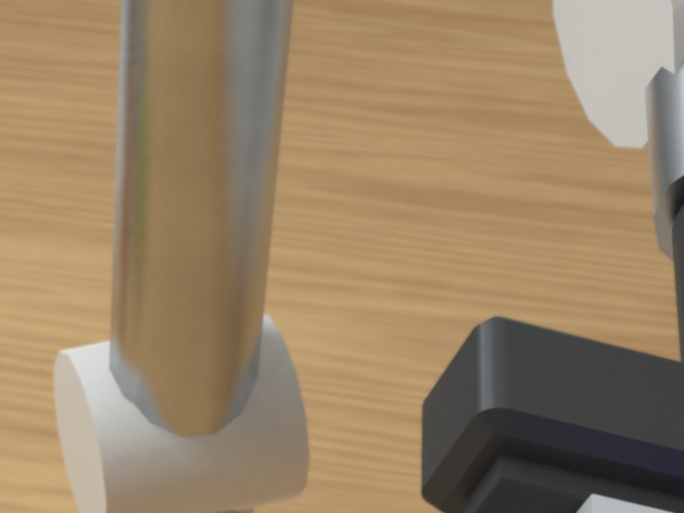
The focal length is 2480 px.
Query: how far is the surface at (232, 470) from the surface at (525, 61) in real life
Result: 0.548m.
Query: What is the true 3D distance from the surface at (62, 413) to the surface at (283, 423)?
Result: 0.08m.
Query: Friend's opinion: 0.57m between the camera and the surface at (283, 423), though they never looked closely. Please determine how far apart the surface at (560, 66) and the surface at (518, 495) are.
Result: 0.864m.
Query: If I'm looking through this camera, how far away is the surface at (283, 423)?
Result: 0.807m.
